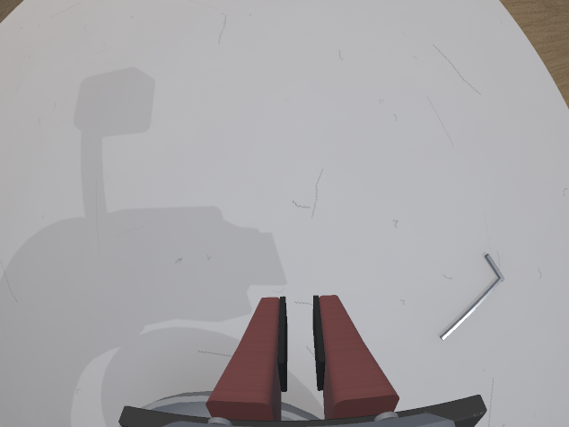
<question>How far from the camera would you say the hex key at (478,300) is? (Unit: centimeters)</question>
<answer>approximately 14.7 centimeters</answer>
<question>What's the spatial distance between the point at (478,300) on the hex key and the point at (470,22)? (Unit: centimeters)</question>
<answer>approximately 19.2 centimeters</answer>
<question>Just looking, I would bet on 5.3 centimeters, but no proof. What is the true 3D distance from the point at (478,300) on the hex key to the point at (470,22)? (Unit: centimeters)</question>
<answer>approximately 19.2 centimeters</answer>
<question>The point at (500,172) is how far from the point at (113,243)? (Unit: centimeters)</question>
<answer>approximately 24.5 centimeters</answer>
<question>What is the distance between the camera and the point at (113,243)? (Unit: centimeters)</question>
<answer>approximately 17.4 centimeters</answer>
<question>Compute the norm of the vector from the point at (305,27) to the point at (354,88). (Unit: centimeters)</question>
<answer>approximately 5.6 centimeters</answer>
